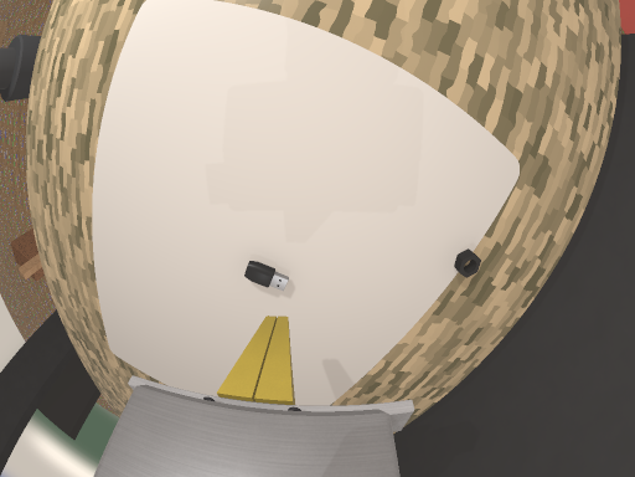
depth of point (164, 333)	239 millimeters
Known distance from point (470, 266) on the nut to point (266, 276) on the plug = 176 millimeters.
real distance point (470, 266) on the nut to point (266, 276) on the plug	176 millimeters
